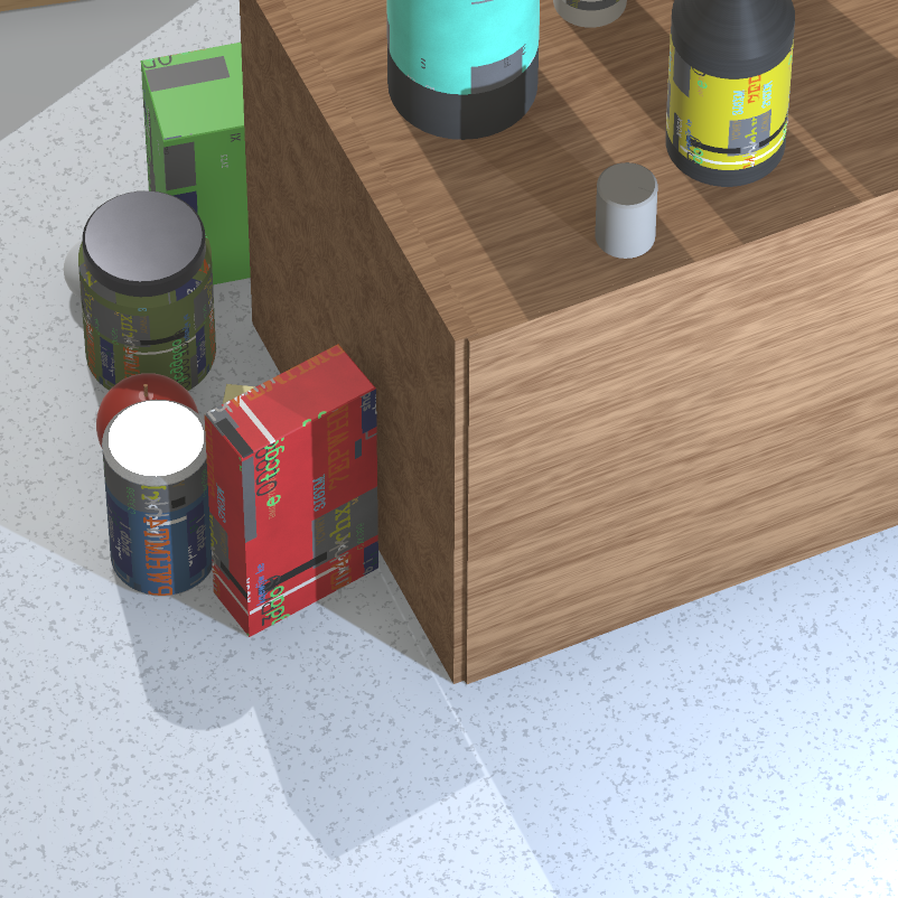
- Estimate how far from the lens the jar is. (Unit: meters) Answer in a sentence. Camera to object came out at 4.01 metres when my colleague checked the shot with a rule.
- That's 4.01 metres.
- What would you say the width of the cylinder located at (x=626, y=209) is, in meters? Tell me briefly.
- 0.04 metres
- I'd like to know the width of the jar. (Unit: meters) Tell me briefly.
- 0.09 metres wide.
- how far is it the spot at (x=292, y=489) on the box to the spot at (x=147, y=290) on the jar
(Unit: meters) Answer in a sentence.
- It comes to 0.22 metres.
